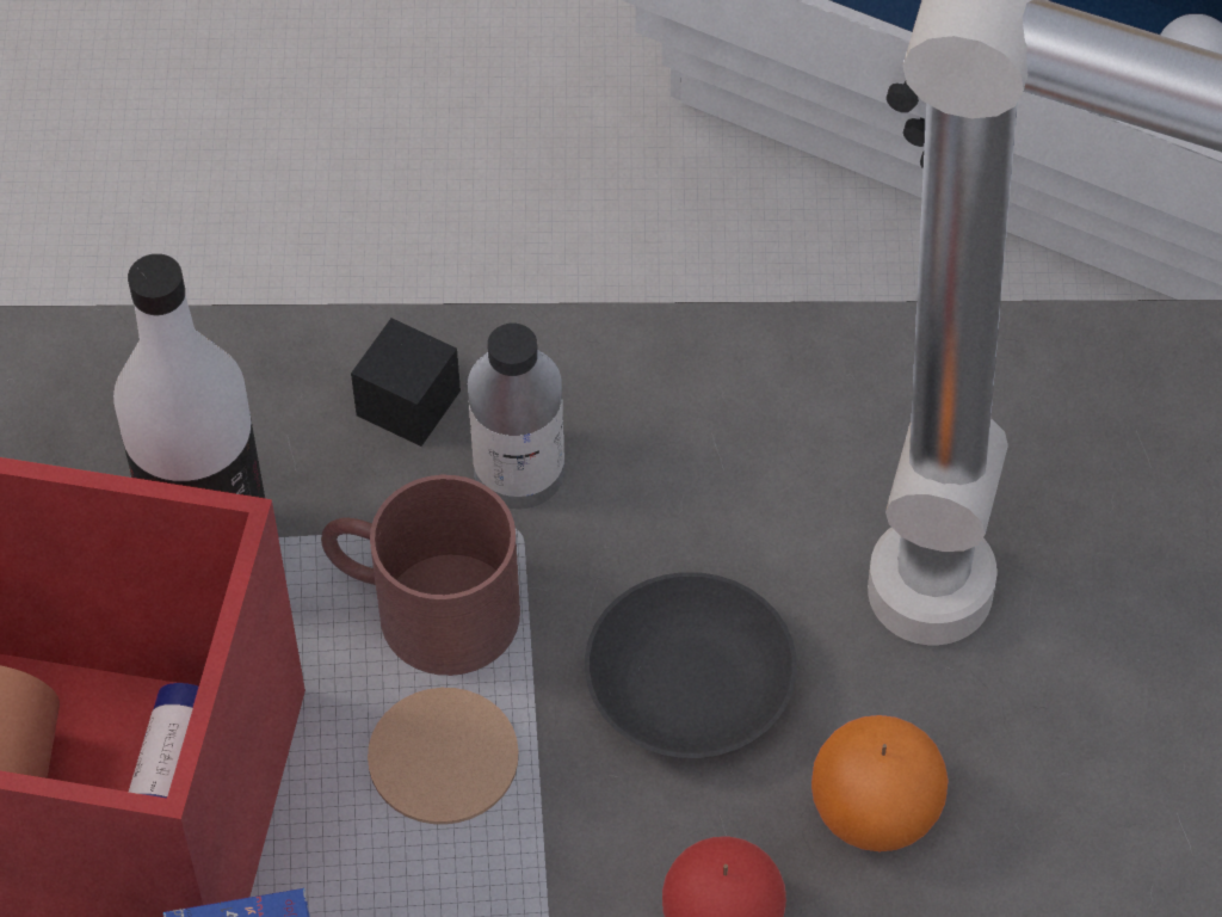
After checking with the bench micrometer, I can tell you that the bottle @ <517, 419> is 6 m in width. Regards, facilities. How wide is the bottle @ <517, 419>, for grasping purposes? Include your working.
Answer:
6 m can't be right, so I'll go by the picture.
Distance from the camera ≈ 201.0 cm
Opposite edges: (470, 418), (562, 414)
Size in pixels = √((562 − 470)² + (418 − 414)²) = 92 px
Focal length ≈ 3280 px
Physical size = distance from the camera × size in pixels / focal length = 201.0 × 92 / 3280 = 5.6 cm
